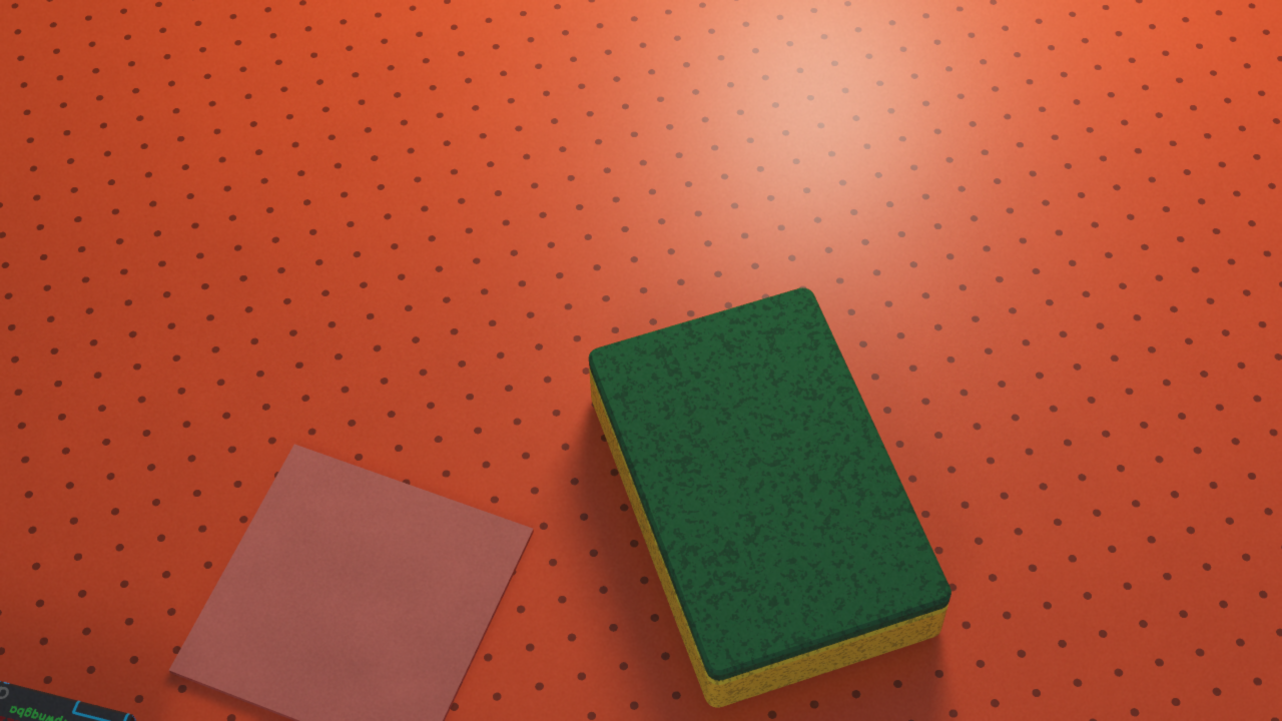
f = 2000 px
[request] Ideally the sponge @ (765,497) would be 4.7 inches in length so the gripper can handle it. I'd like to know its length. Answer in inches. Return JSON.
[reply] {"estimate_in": 4.4}
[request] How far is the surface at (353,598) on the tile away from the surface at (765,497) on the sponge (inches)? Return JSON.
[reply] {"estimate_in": 4.9}
